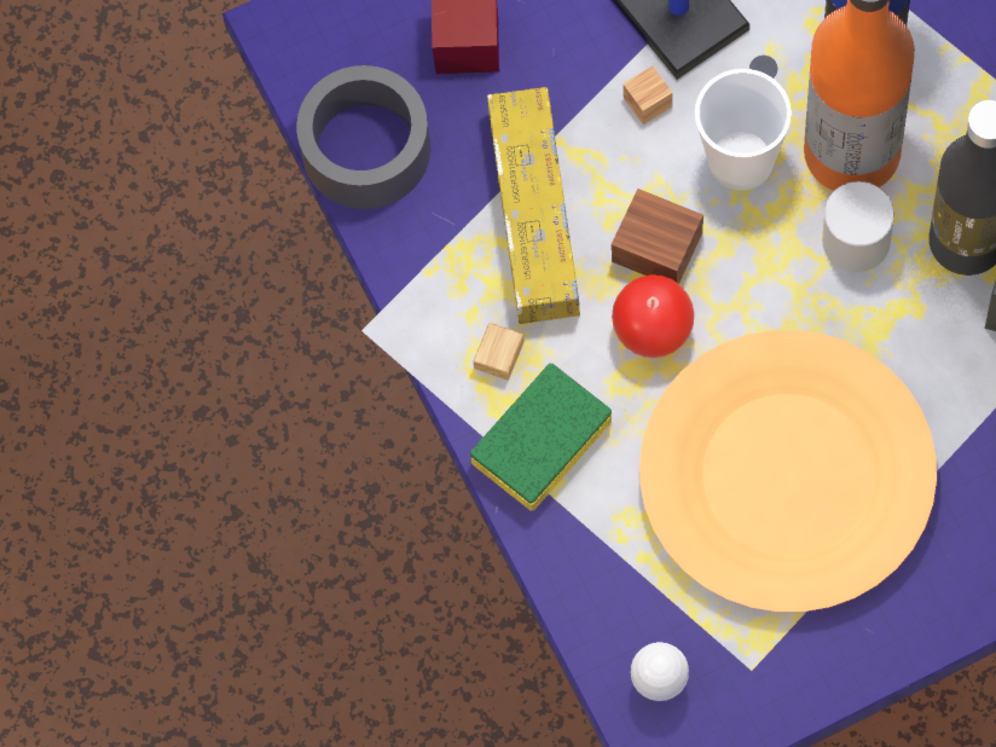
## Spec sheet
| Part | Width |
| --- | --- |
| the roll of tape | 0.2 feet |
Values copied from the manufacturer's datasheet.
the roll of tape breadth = 0.2 feet.
